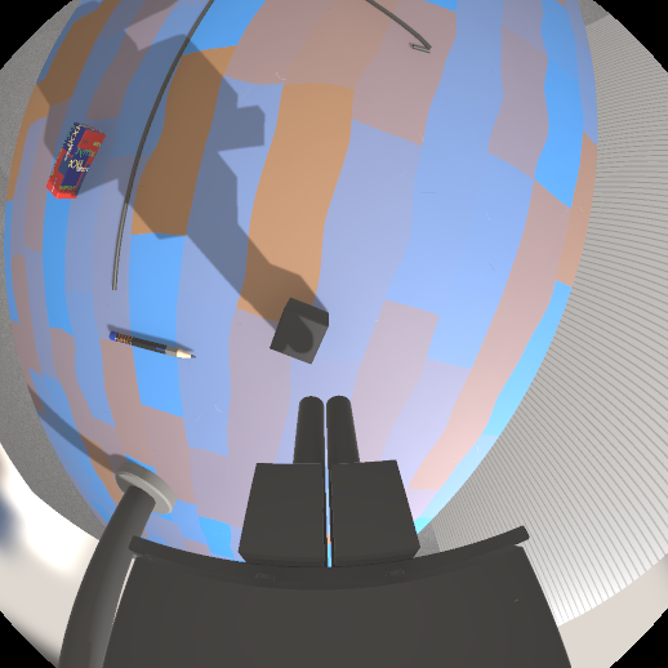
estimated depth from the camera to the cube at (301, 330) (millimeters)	152
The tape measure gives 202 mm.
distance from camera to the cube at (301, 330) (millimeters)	202
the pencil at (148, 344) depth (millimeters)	232
